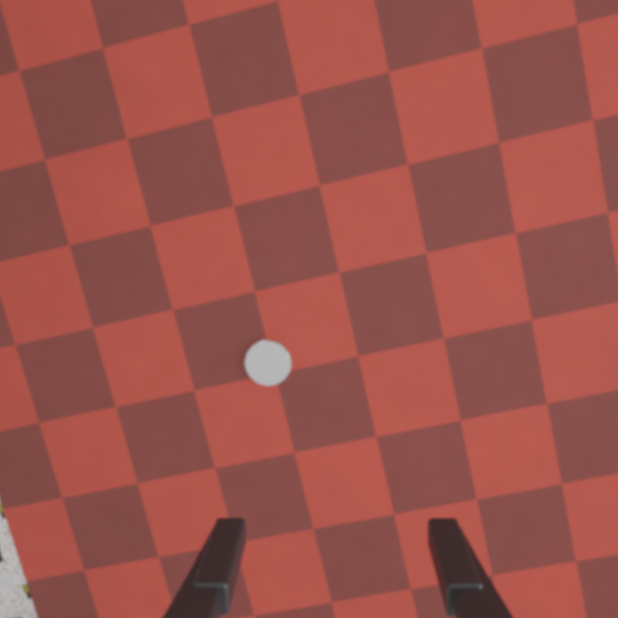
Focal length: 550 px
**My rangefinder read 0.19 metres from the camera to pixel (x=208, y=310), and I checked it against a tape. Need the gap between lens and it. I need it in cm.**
19 centimetres.

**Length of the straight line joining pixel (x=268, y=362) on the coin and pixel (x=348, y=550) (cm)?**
7.6 centimetres.

